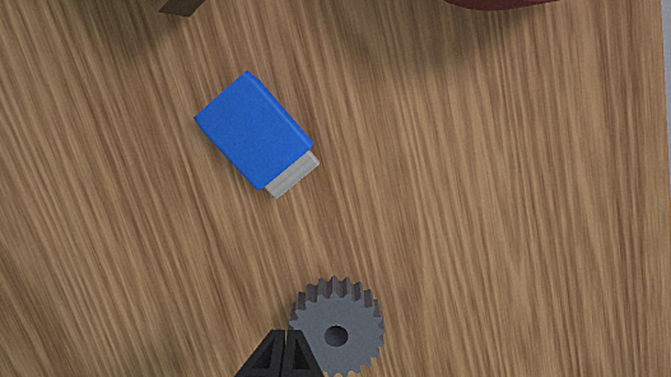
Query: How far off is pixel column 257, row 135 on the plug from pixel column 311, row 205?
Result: about 1.6 inches
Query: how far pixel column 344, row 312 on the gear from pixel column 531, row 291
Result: about 3.6 inches
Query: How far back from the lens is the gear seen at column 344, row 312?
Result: about 8.5 inches
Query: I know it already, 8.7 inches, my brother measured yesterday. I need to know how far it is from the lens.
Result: 8.7 inches
